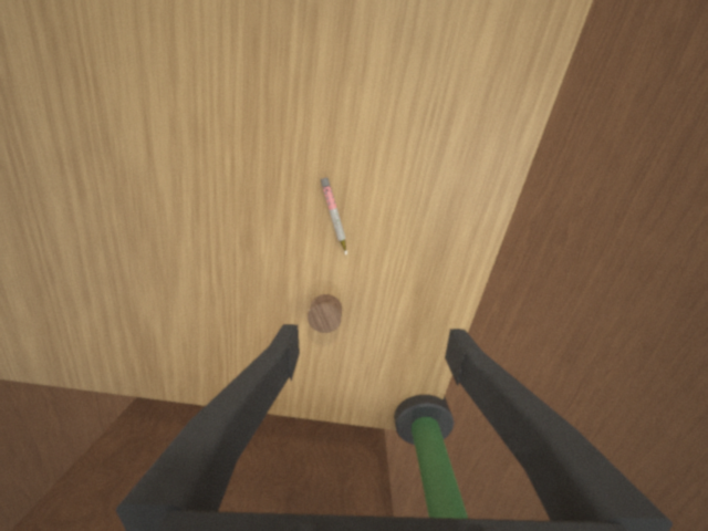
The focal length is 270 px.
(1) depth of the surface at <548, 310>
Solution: 43 inches
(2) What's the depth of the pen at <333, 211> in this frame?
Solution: 12.1 inches
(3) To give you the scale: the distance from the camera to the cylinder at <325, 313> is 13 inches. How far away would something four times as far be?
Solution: 52 inches
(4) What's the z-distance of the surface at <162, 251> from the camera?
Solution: 13.1 inches
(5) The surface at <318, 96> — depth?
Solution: 10.7 inches
